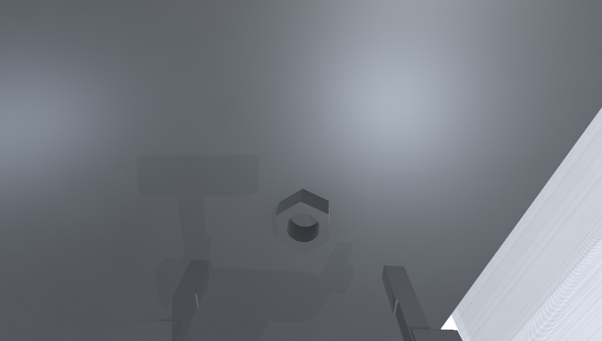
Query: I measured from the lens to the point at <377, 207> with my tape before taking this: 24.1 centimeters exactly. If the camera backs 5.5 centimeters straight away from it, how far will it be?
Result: 29.6 centimeters.
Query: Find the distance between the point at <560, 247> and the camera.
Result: 58.4 centimeters.
